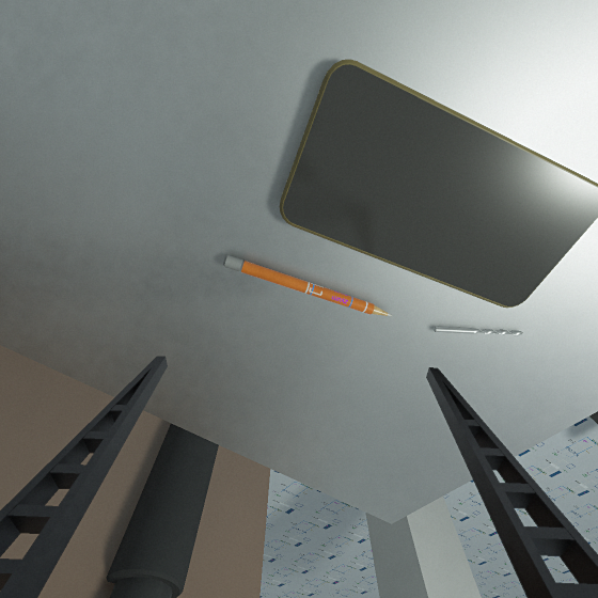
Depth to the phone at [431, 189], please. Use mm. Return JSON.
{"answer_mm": 158}
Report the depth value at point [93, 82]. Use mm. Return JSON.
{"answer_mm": 143}
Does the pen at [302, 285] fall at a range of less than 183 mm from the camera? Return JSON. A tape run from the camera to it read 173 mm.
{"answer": true}
